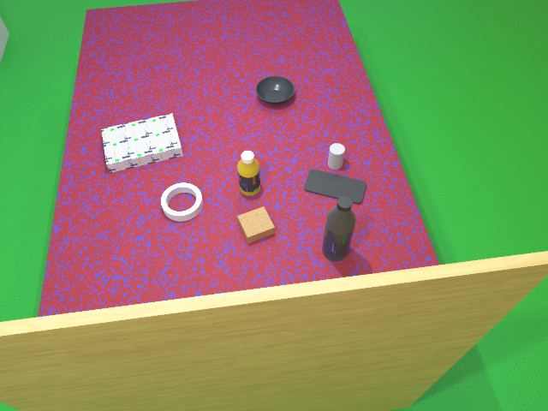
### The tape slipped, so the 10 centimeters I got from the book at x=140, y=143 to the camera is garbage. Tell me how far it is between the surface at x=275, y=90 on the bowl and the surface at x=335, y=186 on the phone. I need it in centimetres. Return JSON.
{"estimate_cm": 40.1}

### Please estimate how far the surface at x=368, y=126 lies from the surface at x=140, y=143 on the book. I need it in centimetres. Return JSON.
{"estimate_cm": 63.7}

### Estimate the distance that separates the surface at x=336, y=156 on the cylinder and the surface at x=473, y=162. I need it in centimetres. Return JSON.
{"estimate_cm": 110.1}

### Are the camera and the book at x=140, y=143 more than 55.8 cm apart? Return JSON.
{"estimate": true}

